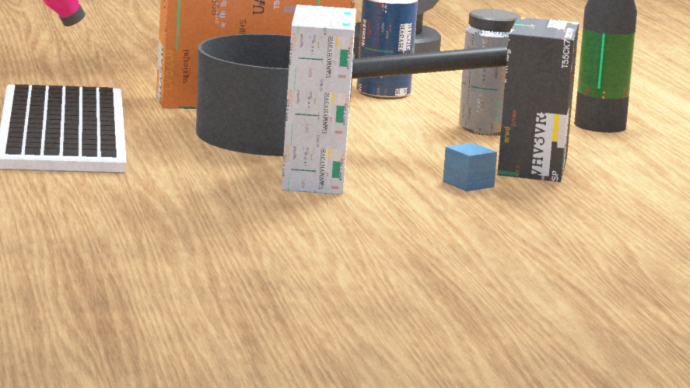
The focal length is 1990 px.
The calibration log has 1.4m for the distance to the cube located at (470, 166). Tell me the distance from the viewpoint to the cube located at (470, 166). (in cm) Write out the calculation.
Distance from the camera ~ 140.0 cm (your figure)
No estimate is needed, so the answer is 140.0 cm.
